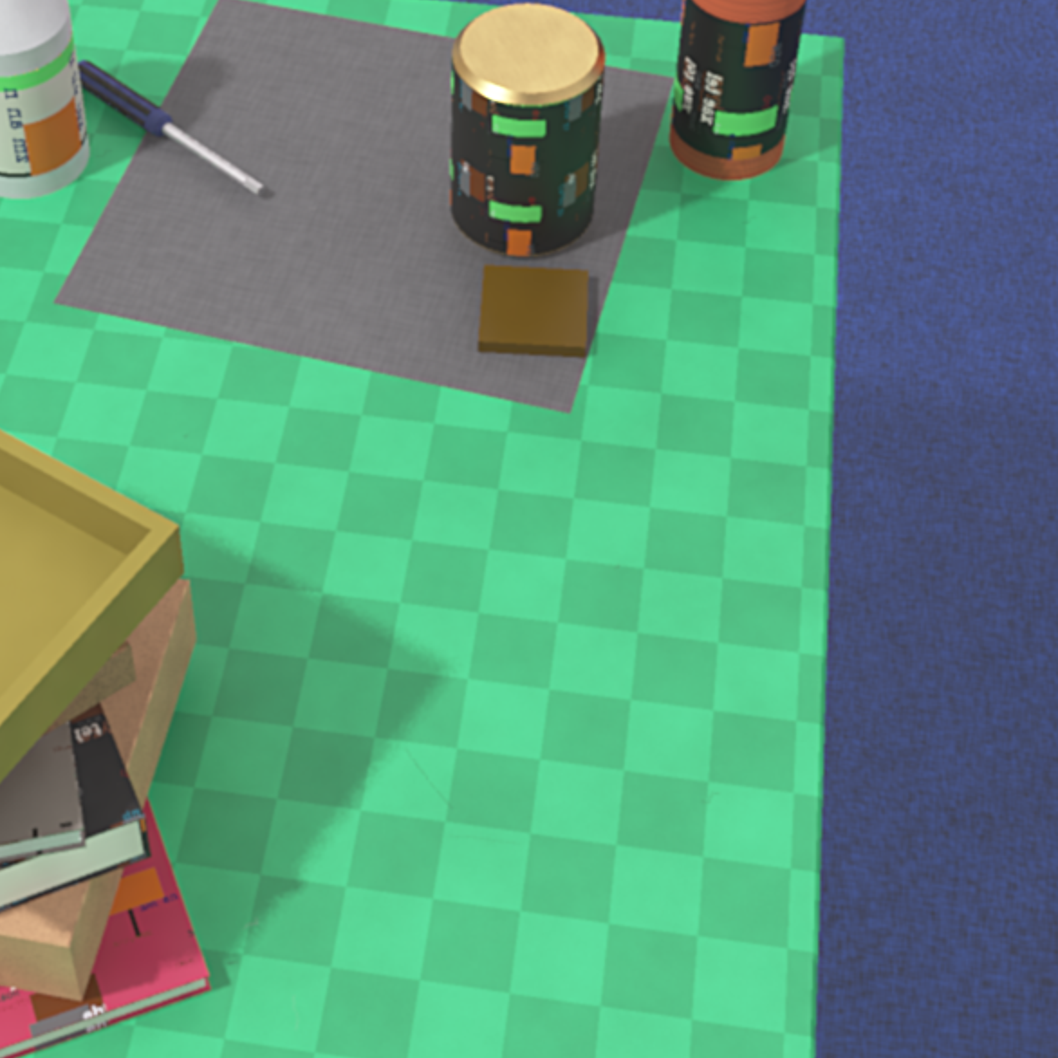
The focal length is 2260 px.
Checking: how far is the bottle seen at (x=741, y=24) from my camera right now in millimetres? Looks like 1104 mm.
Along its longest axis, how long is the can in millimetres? 125 mm or so.
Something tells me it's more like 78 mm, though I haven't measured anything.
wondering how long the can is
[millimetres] I'd put the can at 125 mm.
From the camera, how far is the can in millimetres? Approximately 1074 mm.
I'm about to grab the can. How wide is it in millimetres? Maybe 71 mm.
